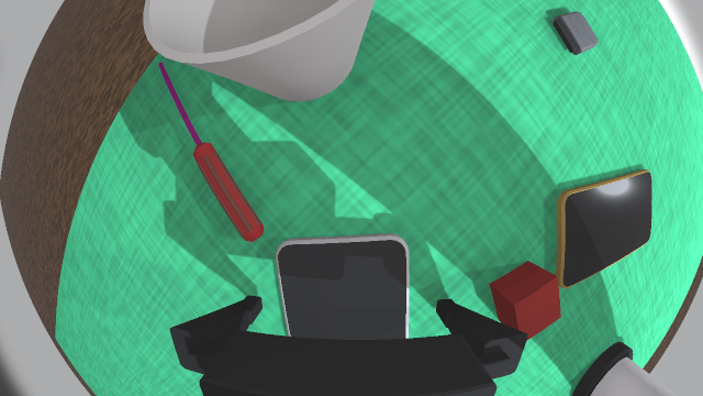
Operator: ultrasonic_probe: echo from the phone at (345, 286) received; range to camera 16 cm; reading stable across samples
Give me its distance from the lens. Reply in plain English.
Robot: Depth: 16 cm.
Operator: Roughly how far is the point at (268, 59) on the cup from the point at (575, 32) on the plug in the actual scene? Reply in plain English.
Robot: 25.7 cm
